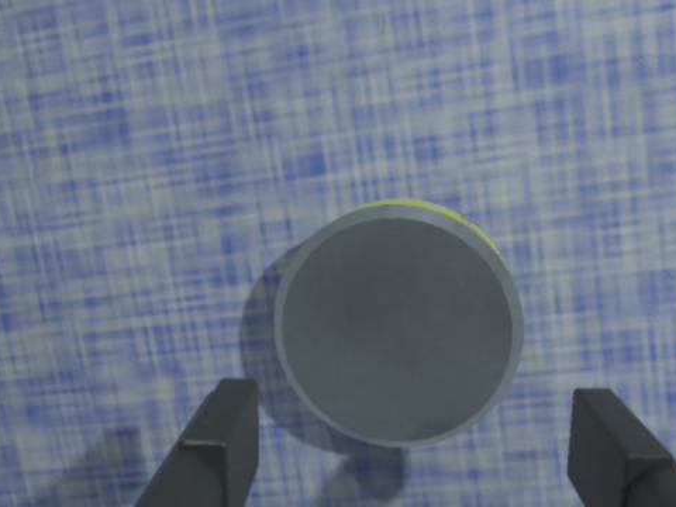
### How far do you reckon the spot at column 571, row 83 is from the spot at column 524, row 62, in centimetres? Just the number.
1.8

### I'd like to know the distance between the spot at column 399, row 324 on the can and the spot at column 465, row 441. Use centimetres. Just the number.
7

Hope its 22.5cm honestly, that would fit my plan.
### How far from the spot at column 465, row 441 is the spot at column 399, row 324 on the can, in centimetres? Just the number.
7

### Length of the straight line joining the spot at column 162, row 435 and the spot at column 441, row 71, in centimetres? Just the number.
18.7

